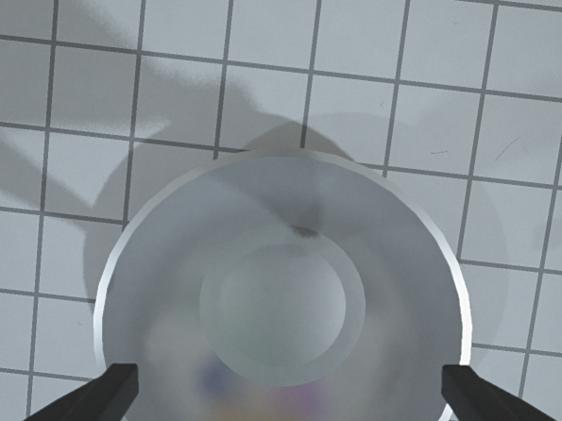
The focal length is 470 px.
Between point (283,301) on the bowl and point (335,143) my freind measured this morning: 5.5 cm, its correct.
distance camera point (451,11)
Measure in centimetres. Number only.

14.8

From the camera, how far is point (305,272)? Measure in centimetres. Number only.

15.4

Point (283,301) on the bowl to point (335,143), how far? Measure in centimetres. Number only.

5.5

